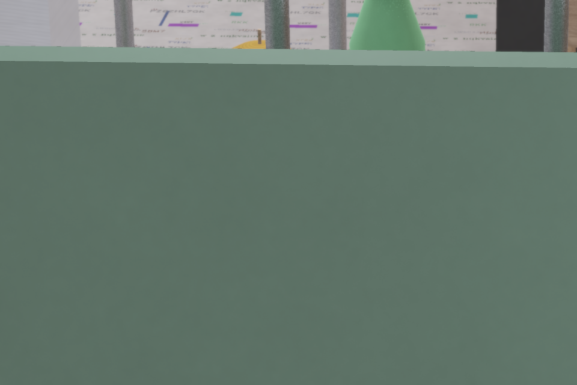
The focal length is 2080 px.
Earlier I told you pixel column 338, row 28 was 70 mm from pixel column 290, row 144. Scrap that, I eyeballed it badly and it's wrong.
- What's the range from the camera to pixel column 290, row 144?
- 873 mm
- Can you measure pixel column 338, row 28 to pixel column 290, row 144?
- 666 mm
